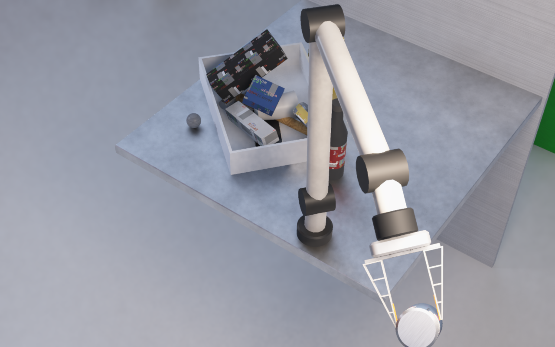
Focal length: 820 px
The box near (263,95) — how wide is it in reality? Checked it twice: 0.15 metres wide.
0.15 metres

